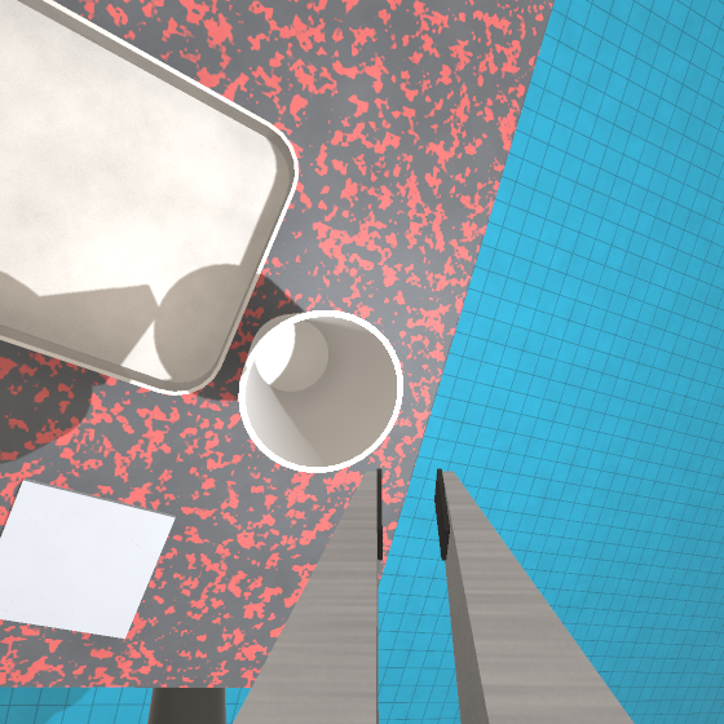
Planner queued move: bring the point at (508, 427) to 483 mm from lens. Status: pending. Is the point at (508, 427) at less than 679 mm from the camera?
No.
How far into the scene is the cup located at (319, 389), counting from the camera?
333 mm.
